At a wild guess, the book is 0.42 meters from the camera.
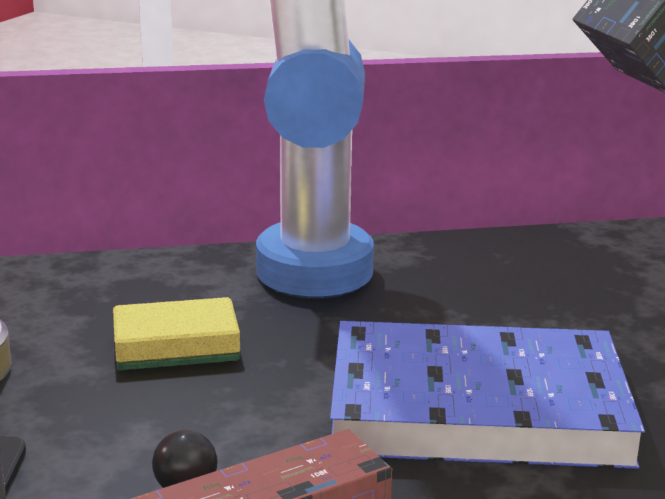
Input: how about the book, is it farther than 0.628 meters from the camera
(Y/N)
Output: Y
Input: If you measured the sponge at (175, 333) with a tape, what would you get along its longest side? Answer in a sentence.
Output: I make the sponge at (175, 333) about 0.091 meters.
